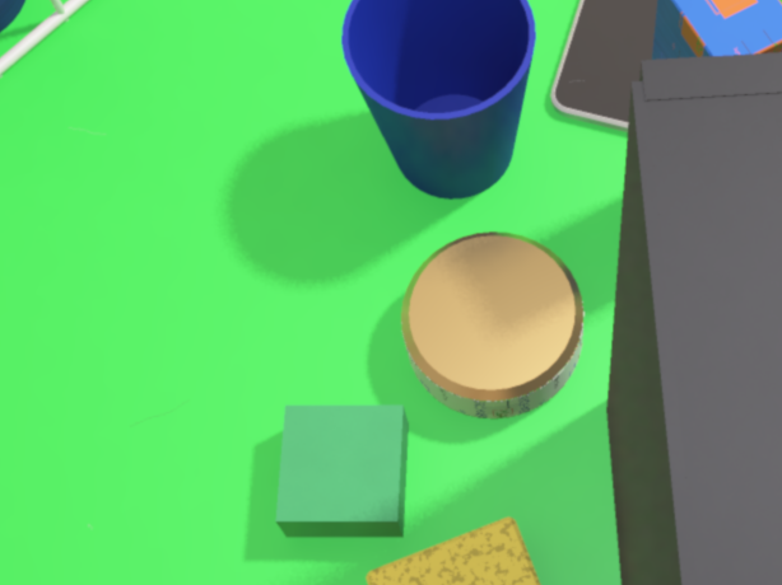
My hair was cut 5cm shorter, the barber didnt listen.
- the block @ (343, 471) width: 5.6cm
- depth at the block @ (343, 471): 72cm
